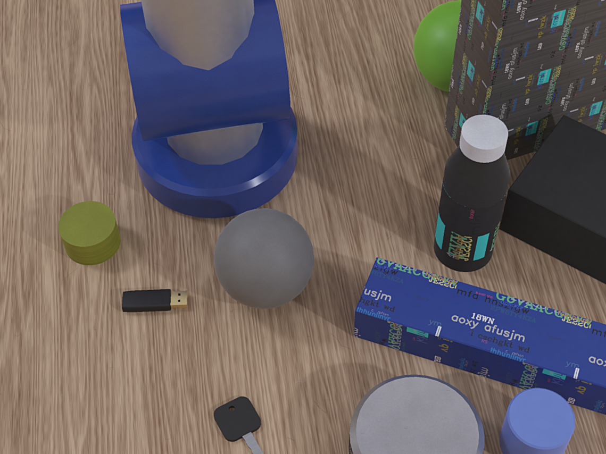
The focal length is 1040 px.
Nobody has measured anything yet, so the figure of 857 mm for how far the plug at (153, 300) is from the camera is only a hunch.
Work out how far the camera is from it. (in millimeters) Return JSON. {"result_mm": 746}
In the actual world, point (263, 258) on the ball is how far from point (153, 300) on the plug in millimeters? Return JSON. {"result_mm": 99}
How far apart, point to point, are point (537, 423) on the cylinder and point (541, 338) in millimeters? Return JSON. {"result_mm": 64}
